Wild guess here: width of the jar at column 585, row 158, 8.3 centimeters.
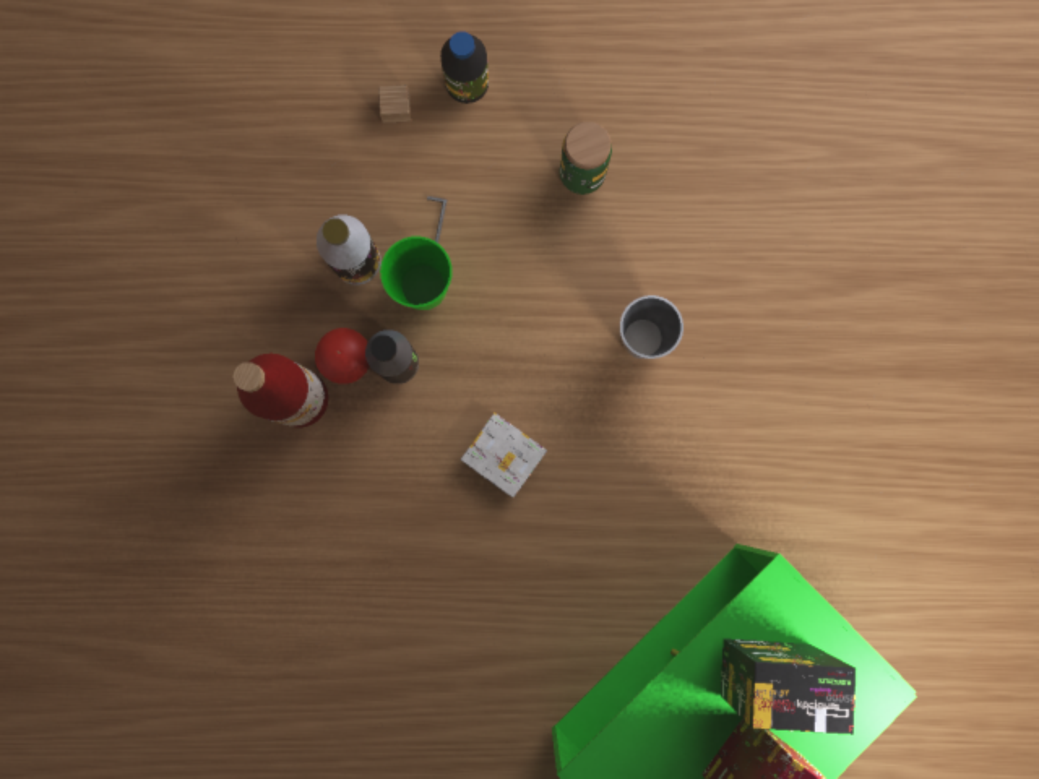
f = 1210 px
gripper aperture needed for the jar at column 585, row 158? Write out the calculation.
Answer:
Depth ≈ 147.8 cm
Edge pixels: (560, 158), (609, 158)
Size in pixels = 609 − 560 = 49 px
Actual size = depth × size in pixels / focal length = 147.8 × 49 / 1210 = 6.0 cm
